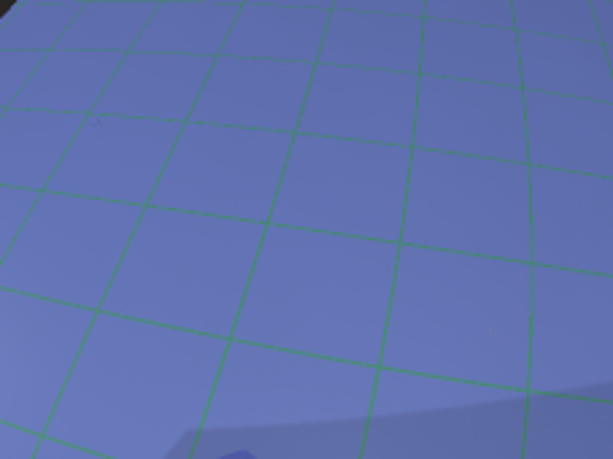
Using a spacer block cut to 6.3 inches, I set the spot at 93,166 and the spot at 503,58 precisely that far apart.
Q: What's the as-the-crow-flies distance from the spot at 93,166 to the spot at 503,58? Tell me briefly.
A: 6.3 inches, as you mentioned.
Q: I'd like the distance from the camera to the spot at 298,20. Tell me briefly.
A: That's 9.8 inches.
